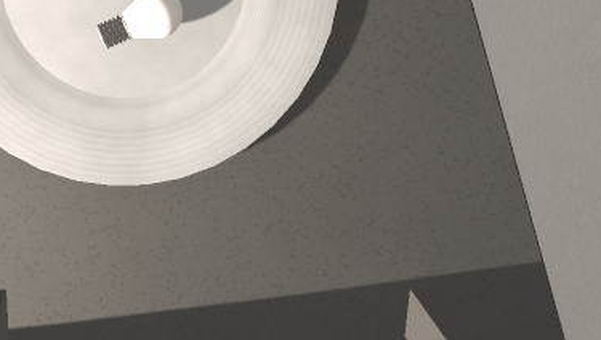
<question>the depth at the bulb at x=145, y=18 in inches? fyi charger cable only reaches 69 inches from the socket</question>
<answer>14.3</answer>
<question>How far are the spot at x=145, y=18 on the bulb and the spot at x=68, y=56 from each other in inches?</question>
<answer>2.4</answer>
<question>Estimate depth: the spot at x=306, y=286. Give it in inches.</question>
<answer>19</answer>
